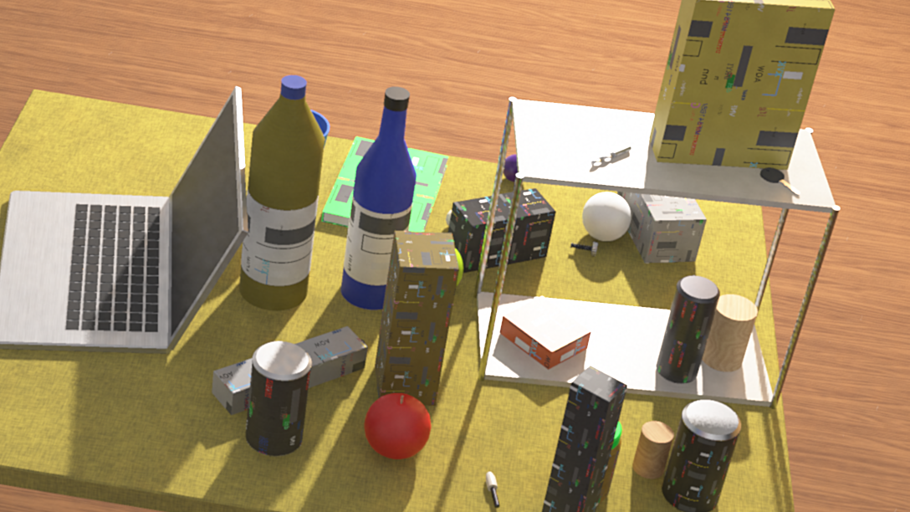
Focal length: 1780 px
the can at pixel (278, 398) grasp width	0.06 m
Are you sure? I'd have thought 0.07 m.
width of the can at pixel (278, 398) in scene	0.06 m
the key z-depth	2.06 m
